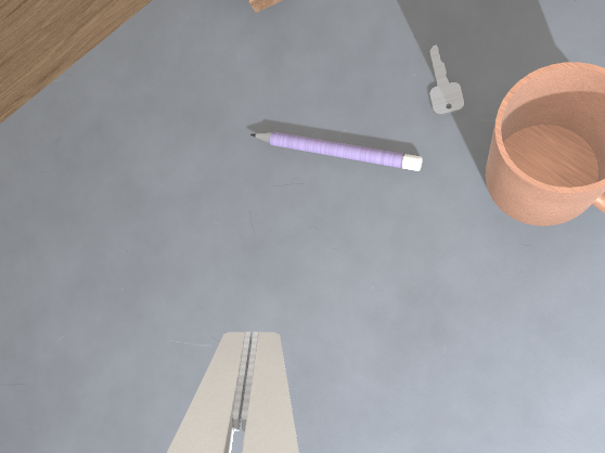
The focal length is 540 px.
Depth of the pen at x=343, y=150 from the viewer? 0.387 m.
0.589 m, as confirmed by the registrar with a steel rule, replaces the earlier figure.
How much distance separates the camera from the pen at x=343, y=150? 0.589 m.
